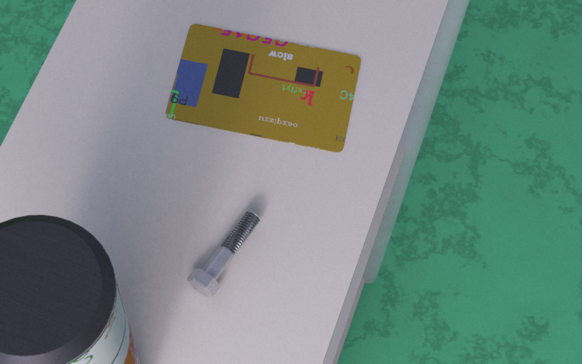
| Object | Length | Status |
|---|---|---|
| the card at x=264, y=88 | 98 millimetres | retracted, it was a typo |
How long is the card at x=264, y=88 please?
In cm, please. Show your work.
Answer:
Depth ≈ 54.3 cm
Endpoints: (177, 70), (351, 105)
Size in the image = sqrt((351 - 177)^2 + (105 - 70)^2) = 177 px
Focal length ≈ 1130 px
True size = depth * size in the image / focal length = 54.3 * 177 / 1130 = 8.5 cm
